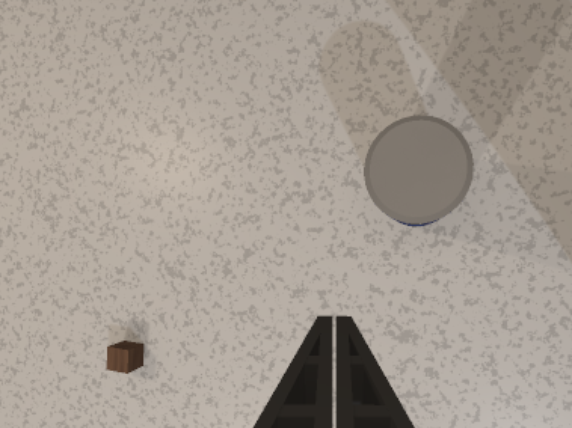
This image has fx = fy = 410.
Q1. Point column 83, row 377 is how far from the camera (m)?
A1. About 0.461 metres

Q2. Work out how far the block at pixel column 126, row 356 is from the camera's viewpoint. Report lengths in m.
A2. About 0.417 metres

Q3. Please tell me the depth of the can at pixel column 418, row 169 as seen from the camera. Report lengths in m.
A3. About 0.244 metres

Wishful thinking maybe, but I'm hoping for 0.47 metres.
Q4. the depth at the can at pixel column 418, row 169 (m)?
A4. About 0.244 metres

